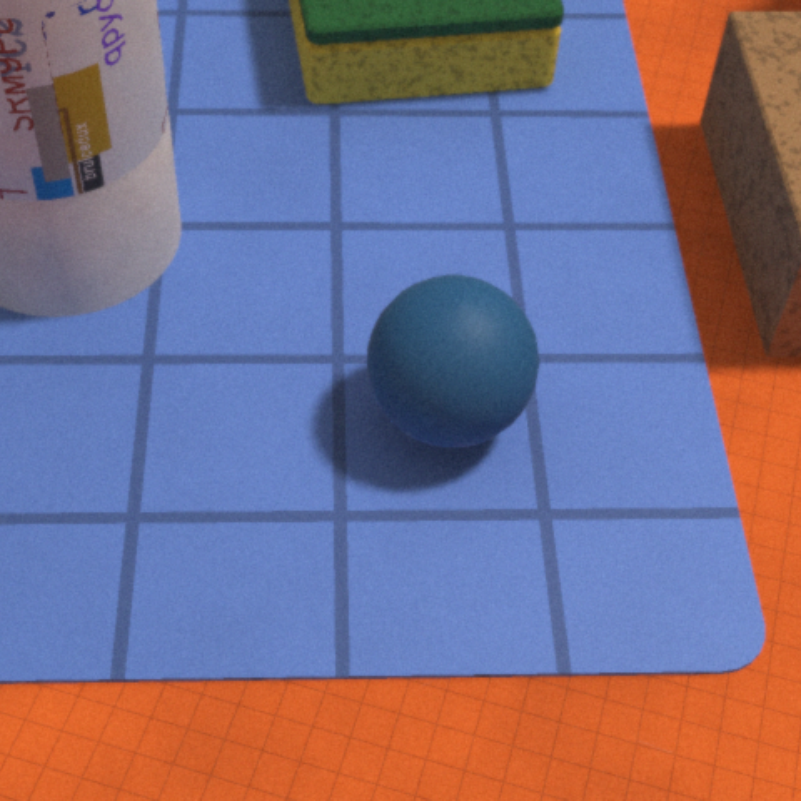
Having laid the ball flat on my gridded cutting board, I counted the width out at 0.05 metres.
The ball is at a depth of 0.398 metres.
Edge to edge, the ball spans 0.05 metres.
